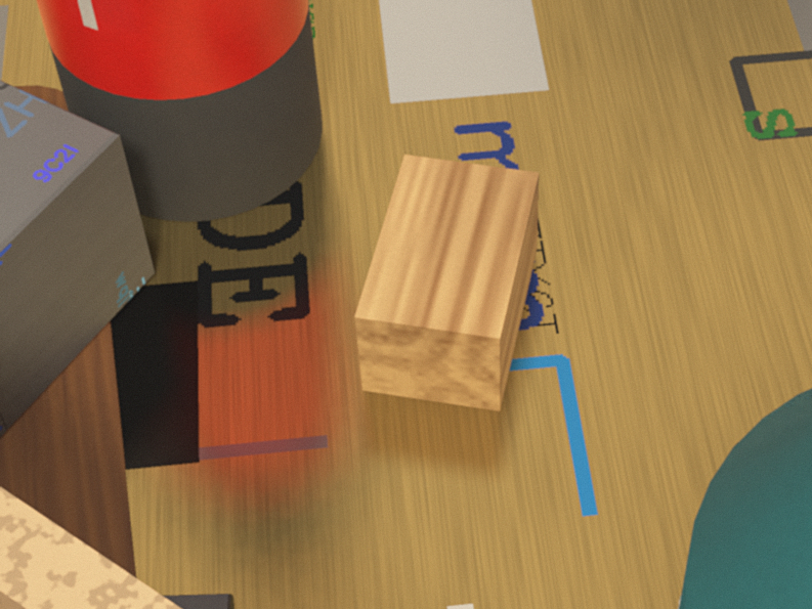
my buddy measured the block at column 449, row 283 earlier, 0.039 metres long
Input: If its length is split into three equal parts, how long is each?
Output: 0.013 metres
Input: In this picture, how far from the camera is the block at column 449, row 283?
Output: ~0.254 metres
